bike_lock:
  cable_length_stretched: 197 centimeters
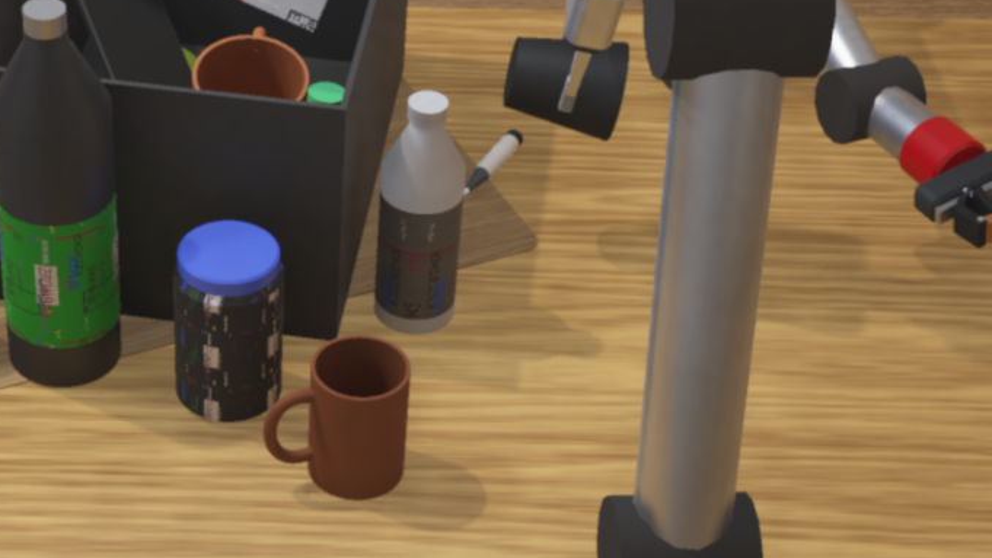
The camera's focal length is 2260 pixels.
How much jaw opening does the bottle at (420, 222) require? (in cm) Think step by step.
Distance ≈ 172.9 cm
Edge pixels: (379, 209), (461, 216)
Apparent size = √((461 - 379)² + (216 - 209)²) = 82 px
Real size = distance · apparent size / focal length = 172.9 · 82 / 2260 = 6.3 cm
